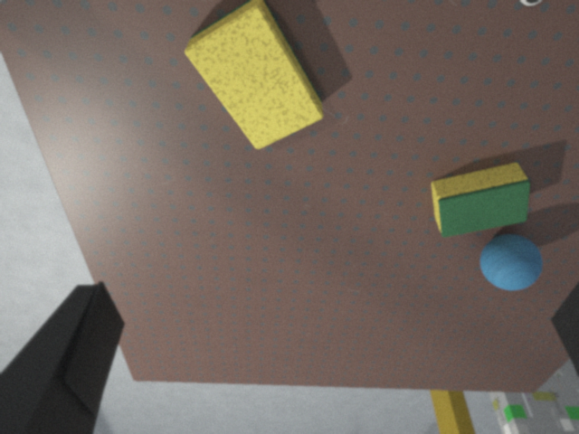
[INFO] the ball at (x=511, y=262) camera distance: 49 cm
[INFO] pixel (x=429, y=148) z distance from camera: 44 cm
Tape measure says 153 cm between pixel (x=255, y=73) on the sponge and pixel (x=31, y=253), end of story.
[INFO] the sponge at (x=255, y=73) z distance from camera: 34 cm
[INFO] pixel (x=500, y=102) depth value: 38 cm
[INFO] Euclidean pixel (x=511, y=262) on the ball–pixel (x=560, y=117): 15 cm
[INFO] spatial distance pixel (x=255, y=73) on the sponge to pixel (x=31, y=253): 153 cm
